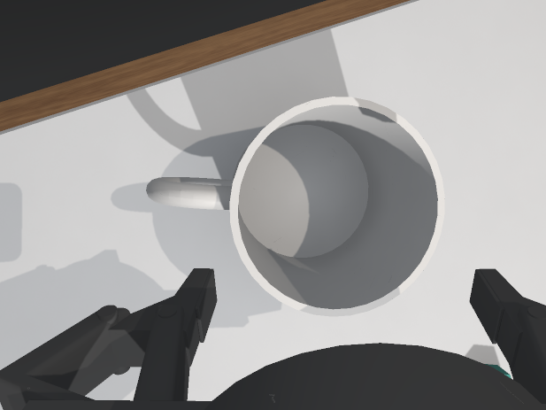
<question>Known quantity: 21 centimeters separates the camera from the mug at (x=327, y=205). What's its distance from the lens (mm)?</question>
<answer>210</answer>
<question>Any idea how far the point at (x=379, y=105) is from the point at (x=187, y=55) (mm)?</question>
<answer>894</answer>
